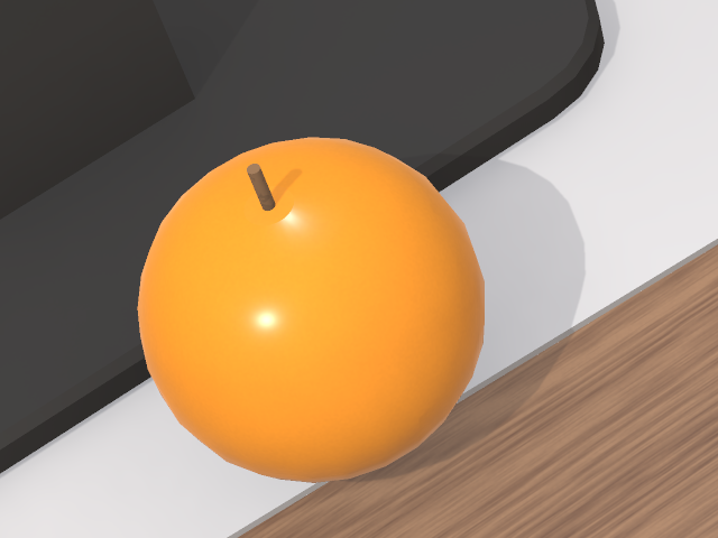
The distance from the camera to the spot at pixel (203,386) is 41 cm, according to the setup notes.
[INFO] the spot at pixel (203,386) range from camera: 41 cm
